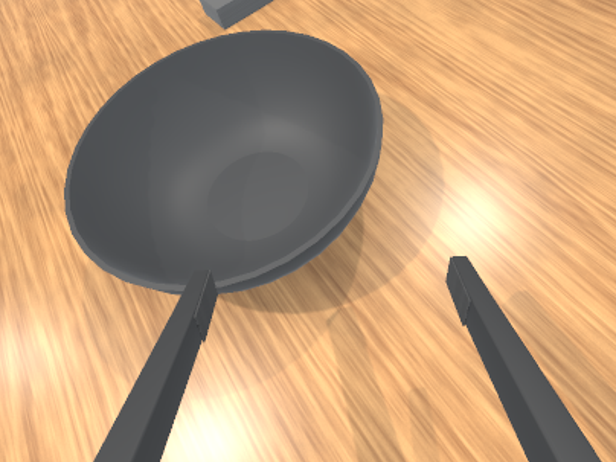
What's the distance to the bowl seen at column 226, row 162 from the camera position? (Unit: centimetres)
30
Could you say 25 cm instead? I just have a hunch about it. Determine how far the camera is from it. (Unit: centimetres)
30
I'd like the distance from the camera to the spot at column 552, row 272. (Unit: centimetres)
21
